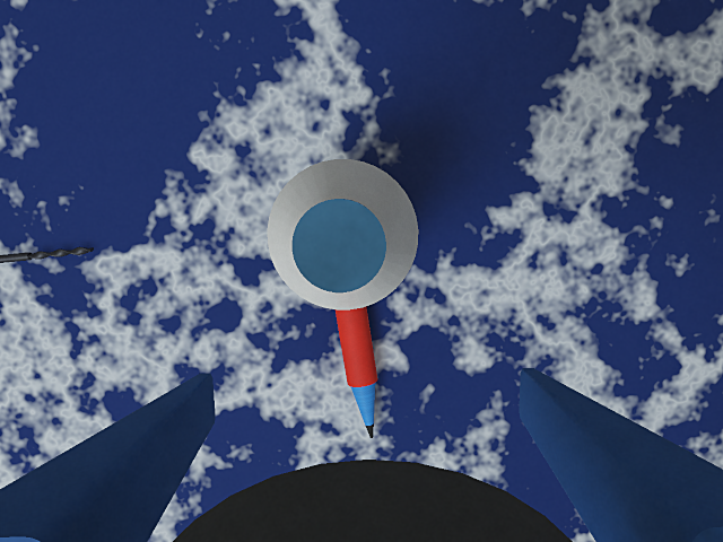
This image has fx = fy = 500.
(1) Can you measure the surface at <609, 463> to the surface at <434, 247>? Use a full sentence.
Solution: The segment joining the surface at <609, 463> and the surface at <434, 247> has a length of 223mm.
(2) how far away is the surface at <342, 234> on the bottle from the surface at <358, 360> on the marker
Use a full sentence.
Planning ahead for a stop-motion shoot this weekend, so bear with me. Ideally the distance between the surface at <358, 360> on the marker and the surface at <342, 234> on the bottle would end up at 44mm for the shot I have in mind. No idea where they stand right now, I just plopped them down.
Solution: Between the surface at <358, 360> on the marker and the surface at <342, 234> on the bottle, the distance is 148mm.
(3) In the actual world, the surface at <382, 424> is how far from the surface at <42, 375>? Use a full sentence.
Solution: The 3D distance between the surface at <382, 424> and the surface at <42, 375> comes to 213mm.
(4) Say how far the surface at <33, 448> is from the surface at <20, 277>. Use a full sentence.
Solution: The Euclidean distance from the surface at <33, 448> to the surface at <20, 277> measures 110mm.
